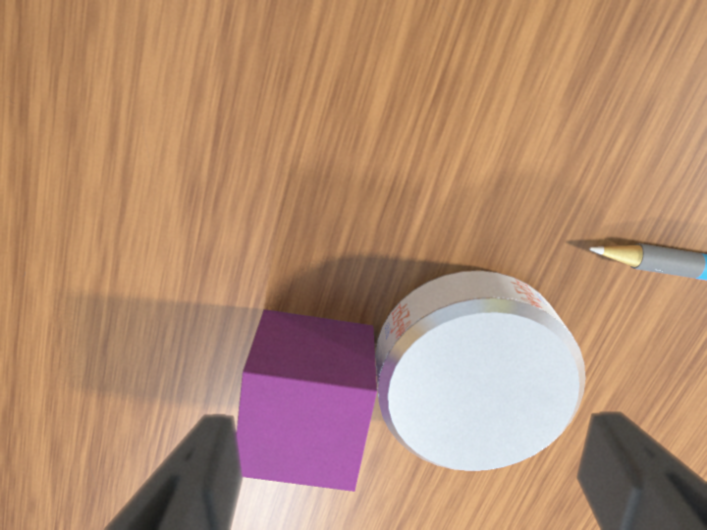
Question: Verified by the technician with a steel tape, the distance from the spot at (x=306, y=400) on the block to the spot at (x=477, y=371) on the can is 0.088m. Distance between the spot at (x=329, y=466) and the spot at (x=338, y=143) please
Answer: 0.165m

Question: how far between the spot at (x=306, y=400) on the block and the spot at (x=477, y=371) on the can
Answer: 0.088m

